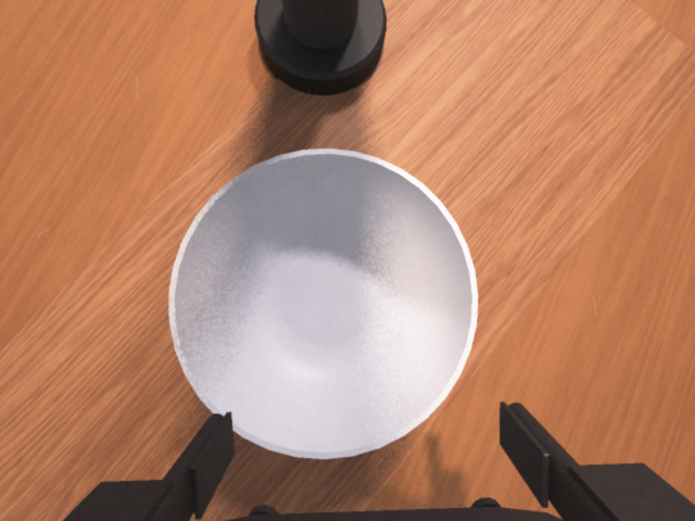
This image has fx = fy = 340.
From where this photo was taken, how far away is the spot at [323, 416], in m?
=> 0.188 m
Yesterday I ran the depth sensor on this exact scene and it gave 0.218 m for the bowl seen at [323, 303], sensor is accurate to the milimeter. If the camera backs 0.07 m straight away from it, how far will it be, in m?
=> 0.288 m
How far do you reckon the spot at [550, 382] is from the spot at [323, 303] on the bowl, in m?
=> 0.162 m
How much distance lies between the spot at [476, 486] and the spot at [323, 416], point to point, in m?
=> 0.116 m
